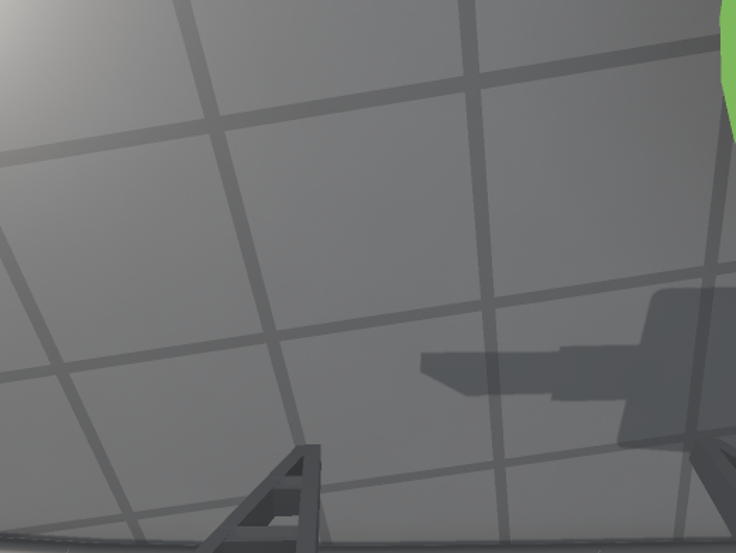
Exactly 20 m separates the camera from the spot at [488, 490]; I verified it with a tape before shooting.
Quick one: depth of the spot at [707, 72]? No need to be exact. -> 14 cm or so.
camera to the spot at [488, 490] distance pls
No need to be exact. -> Roughly 20 cm. The 20 m figure must have the wrong number or unit.
